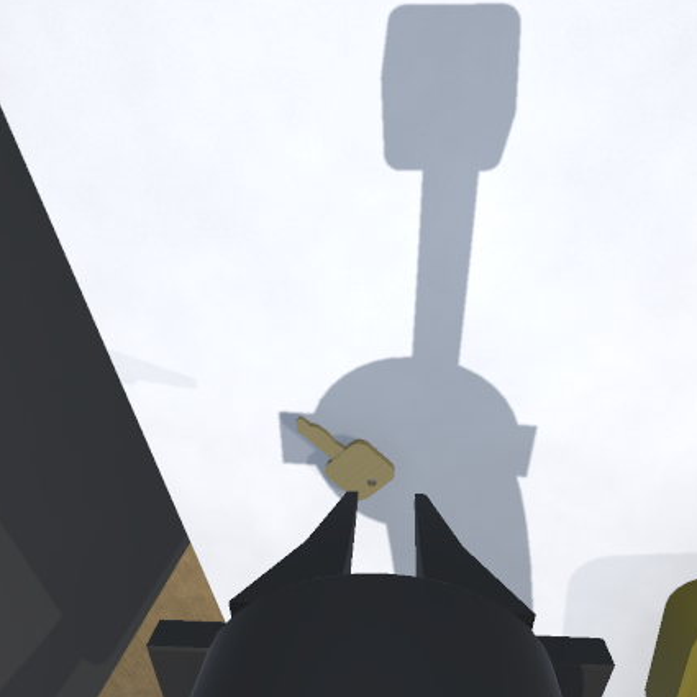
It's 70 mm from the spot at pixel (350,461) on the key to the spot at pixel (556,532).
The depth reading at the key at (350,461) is 122 mm.
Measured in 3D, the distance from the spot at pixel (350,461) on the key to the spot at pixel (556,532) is 70 mm.
